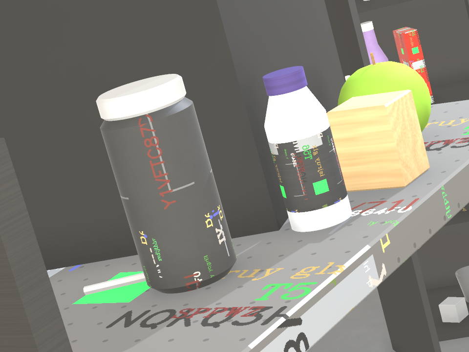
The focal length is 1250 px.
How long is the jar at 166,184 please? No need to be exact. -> Approx. 0.15 metres
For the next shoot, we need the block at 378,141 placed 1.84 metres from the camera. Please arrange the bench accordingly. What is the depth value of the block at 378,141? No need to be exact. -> Approx. 0.94 metres
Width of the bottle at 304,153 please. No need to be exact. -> Approx. 0.05 metres
